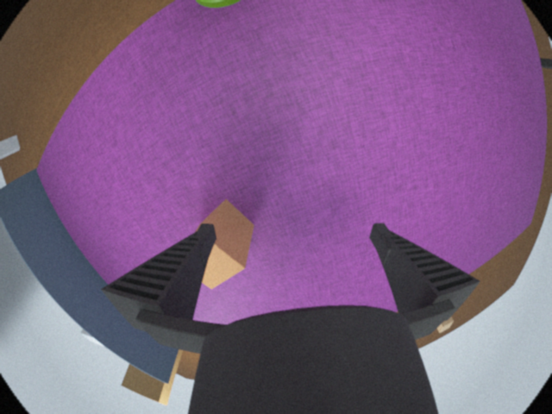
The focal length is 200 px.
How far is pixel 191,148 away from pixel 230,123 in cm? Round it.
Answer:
7 cm
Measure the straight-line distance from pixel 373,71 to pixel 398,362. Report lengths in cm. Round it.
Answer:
29 cm
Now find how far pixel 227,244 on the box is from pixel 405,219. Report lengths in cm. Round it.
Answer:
29 cm
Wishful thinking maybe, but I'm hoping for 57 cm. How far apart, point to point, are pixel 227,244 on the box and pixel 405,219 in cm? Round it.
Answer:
29 cm
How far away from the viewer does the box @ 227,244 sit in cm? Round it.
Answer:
22 cm
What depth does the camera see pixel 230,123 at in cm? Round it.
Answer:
24 cm
